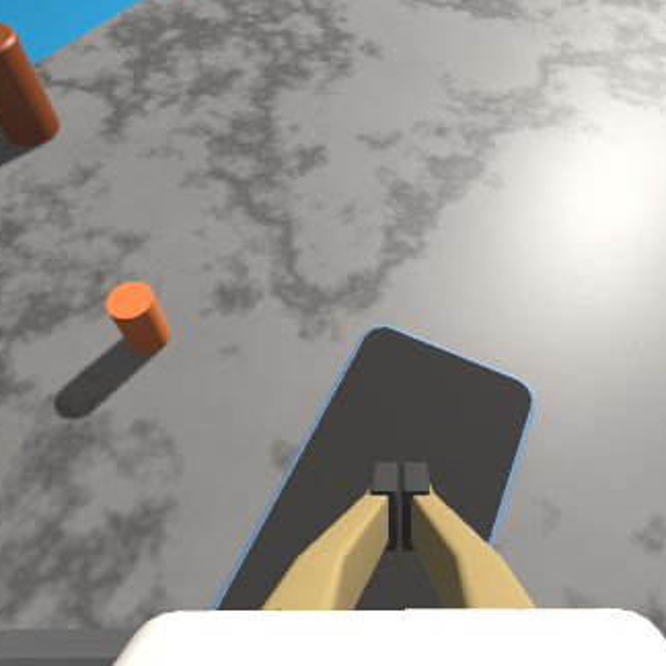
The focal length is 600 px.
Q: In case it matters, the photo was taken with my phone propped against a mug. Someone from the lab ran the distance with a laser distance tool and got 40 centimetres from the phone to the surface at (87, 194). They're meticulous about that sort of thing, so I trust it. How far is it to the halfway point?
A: That comes to 20 centimetres.
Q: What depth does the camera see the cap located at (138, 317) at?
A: The depth is 31 centimetres.
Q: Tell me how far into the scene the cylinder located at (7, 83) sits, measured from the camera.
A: The camera is 38 centimetres from the cylinder located at (7, 83).
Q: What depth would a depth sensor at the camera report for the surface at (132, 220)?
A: 38.8 centimetres.
